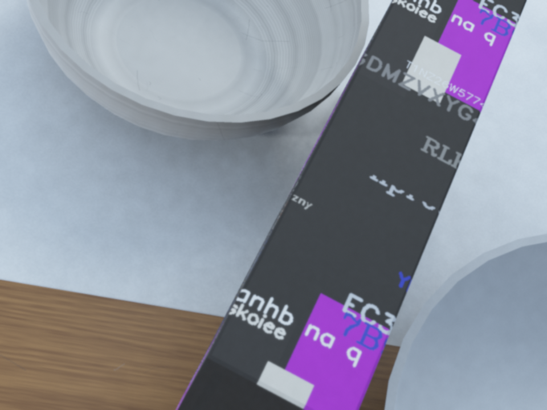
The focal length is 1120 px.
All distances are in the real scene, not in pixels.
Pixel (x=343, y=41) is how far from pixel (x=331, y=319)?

16.3 cm

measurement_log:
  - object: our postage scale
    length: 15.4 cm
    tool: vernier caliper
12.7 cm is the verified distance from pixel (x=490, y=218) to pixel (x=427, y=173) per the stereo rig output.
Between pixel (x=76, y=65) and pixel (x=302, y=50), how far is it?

10.3 cm

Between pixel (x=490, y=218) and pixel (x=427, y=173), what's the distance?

12.7 cm

